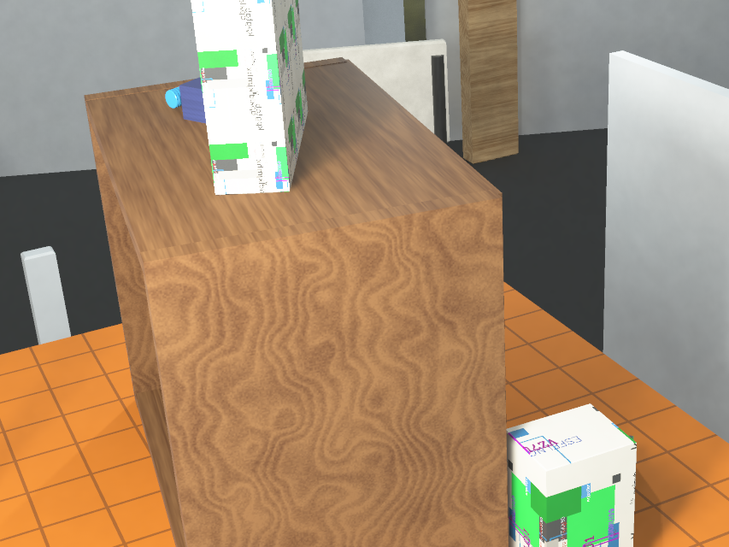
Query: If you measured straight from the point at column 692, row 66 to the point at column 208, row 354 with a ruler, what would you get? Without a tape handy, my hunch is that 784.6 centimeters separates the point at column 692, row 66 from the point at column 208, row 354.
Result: 402.1 centimeters.
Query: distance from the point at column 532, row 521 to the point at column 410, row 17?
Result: 333.9 centimeters.
